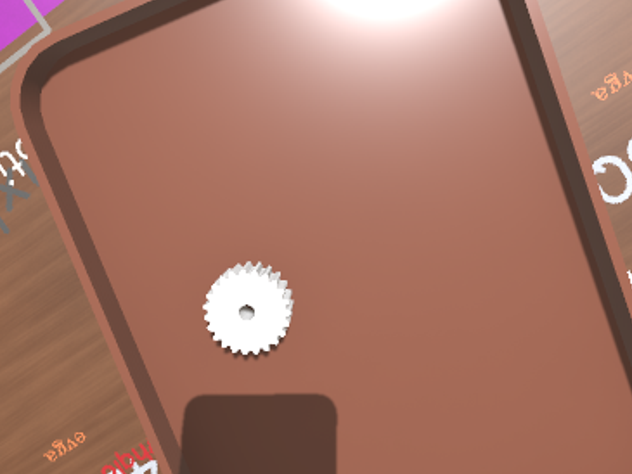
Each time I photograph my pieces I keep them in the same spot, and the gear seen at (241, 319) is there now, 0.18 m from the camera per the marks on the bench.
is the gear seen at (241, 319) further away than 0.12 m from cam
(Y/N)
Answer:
Y
